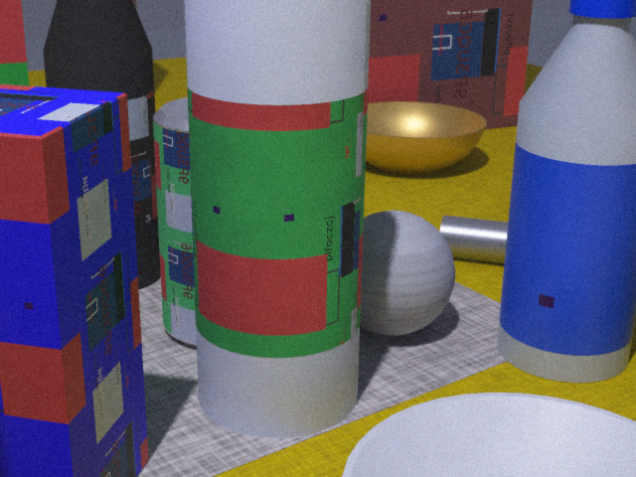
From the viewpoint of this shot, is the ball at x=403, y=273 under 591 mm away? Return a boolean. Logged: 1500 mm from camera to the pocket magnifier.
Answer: true
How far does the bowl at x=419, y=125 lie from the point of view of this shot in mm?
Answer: around 854 mm
